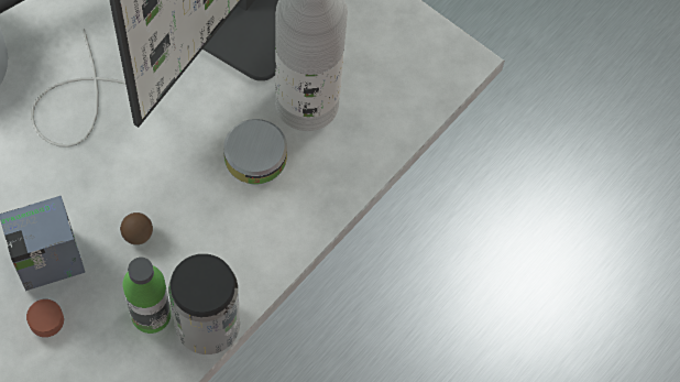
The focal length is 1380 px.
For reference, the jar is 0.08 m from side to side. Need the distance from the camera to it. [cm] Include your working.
Physical size ≈ 8.0 cm, as given
Edge pixels: (171, 305), (237, 301)
Size in pixels = √((237 − 171)² + (305 − 301)²) = 66 px
Distance from the camera = focal length × physical size ÷ size in pixels = 1380 × 8.0 ÷ 66 = 167.3 cm
